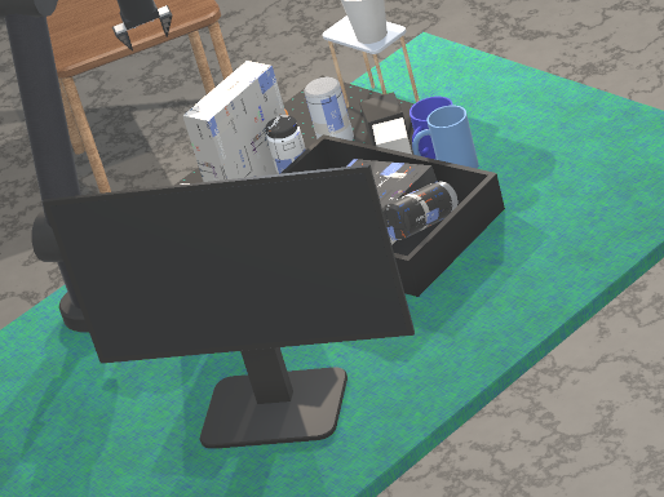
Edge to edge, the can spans 0.07 m.
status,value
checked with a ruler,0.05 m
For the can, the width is 0.05 m.
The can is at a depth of 3.4 m.
